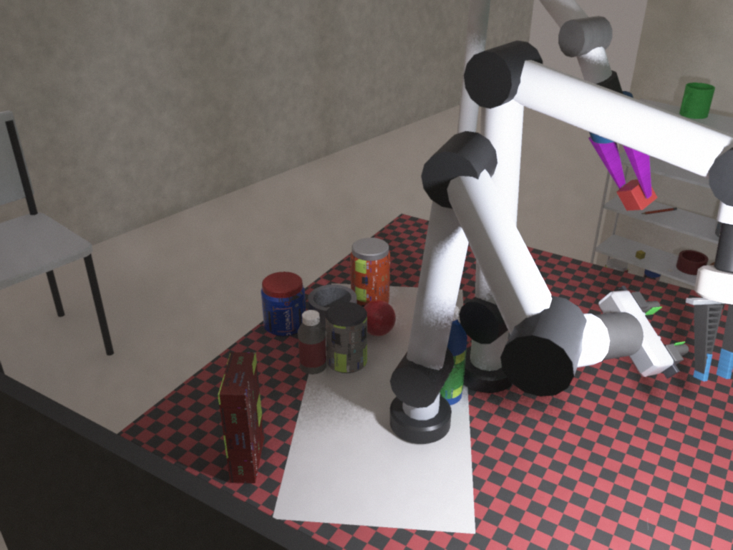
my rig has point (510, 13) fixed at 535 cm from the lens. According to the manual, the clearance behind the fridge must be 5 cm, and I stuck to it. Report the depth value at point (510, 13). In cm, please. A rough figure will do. 535 cm
